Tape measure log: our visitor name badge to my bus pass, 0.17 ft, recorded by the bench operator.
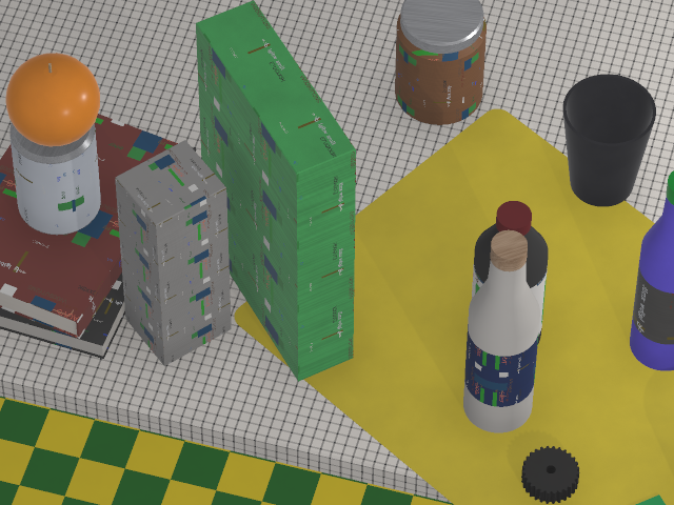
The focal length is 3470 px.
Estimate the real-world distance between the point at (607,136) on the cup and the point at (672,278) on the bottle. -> roughly 0.9 ft
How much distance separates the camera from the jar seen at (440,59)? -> It's roughly 10.3 ft from the lens.
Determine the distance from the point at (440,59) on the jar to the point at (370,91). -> About 0.4 ft apart.
